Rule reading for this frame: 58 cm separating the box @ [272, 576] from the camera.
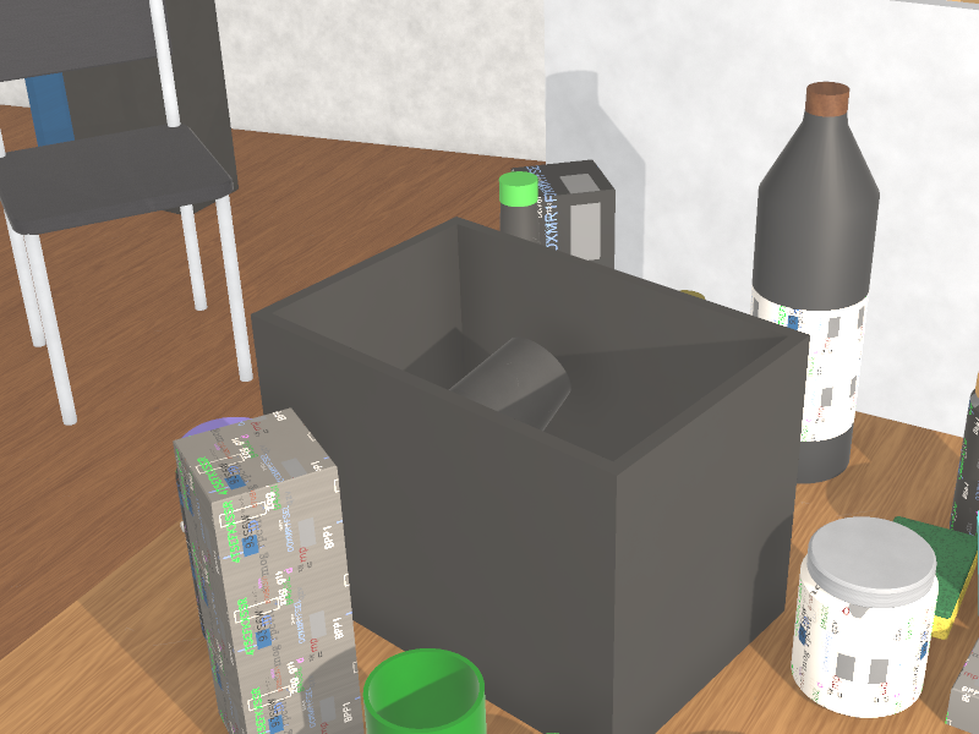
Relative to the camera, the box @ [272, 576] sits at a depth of 58 cm.
